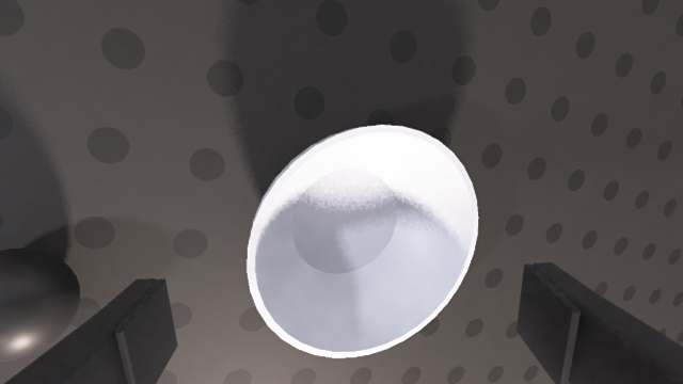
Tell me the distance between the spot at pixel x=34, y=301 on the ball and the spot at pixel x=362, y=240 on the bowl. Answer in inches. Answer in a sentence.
The spot at pixel x=34, y=301 on the ball and the spot at pixel x=362, y=240 on the bowl are 5.4 inches apart.

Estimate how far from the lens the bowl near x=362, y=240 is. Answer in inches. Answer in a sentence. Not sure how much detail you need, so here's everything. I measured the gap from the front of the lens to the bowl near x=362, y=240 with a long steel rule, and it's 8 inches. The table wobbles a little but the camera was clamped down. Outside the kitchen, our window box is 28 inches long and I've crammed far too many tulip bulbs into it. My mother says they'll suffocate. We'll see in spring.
The camera depth at the bowl near x=362, y=240 is 8 inches.

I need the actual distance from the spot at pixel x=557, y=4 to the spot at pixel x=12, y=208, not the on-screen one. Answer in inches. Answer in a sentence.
Taking depth into account, the spot at pixel x=557, y=4 and the spot at pixel x=12, y=208 are 10.9 inches apart.

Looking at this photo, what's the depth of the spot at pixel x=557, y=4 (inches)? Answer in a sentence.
Along the camera's viewing axis, the spot at pixel x=557, y=4 is 8.2 inches out.

